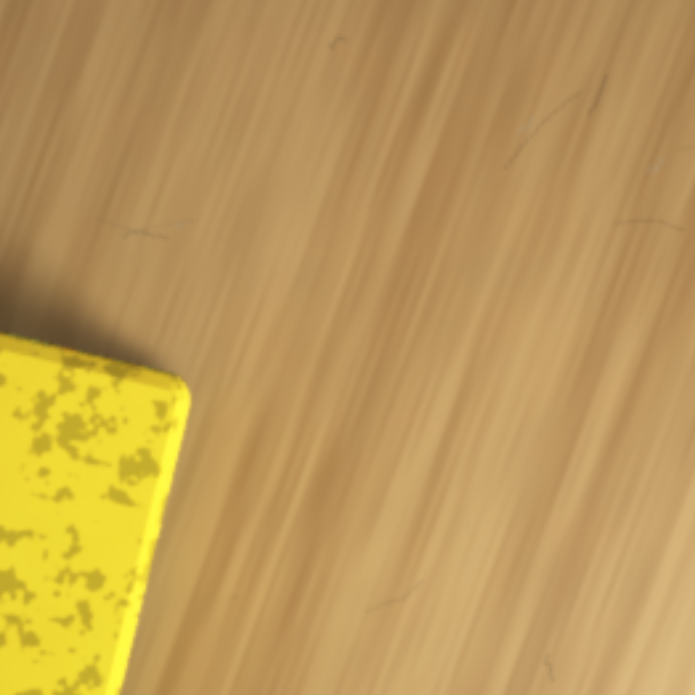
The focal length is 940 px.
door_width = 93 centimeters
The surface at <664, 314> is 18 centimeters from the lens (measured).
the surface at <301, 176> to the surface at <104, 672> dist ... 9 centimeters
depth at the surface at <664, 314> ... 18 centimeters
